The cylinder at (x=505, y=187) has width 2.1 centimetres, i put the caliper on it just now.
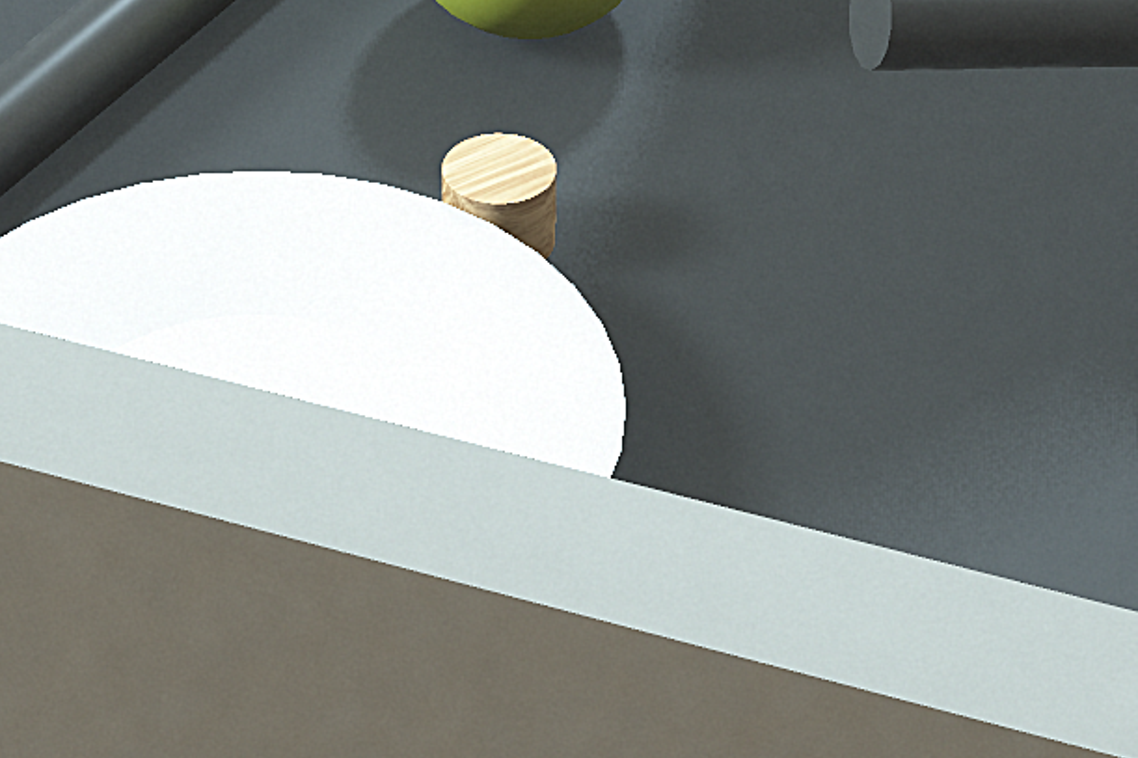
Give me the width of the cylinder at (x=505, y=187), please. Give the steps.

Real size = 2.1 cm (given)
So the width is 2.1 cm.
